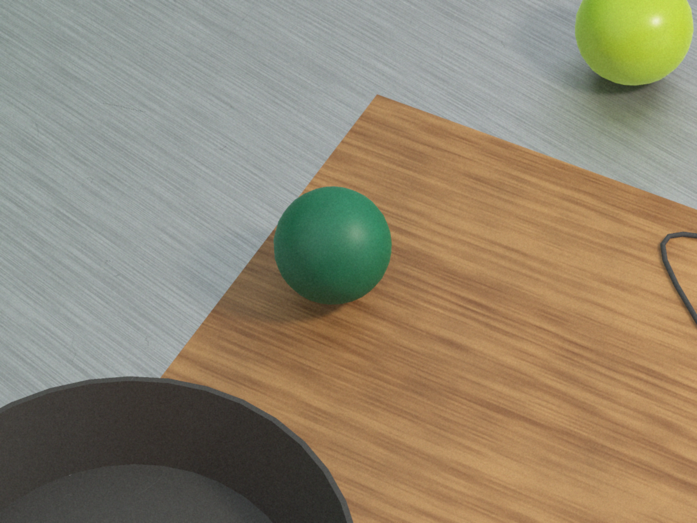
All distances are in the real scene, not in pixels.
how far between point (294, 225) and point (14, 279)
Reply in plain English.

Roughly 17.6 centimetres in a straight line.

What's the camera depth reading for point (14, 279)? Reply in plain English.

Roughly 102.6 centimetres.

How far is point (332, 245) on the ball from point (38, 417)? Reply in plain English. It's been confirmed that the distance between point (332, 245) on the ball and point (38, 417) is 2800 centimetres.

That 2800 centimetres doesn't fit this picture. I'd estimate 18.3 centimetres.

